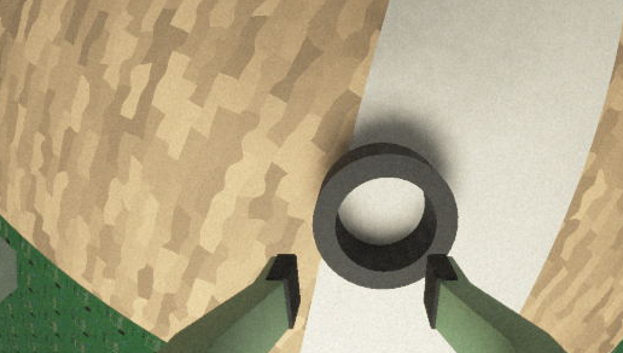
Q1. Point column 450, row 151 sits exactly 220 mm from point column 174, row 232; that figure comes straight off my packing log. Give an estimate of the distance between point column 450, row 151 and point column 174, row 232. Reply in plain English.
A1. The answer is 220 mm.

